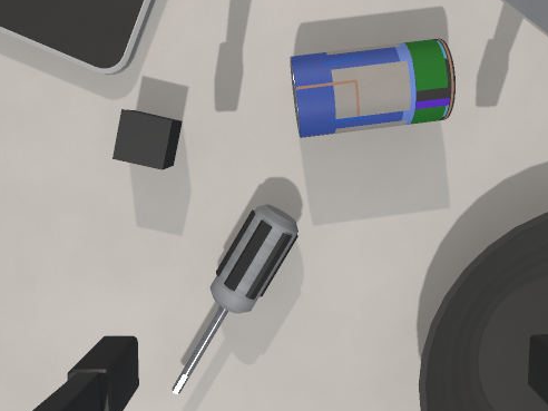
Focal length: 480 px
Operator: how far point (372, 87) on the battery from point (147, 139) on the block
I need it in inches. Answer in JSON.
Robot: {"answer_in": 3.6}
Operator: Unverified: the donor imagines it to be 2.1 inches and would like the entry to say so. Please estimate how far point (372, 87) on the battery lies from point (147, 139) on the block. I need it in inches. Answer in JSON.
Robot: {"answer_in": 3.6}
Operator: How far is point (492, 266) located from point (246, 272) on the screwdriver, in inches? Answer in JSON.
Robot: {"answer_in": 4.2}
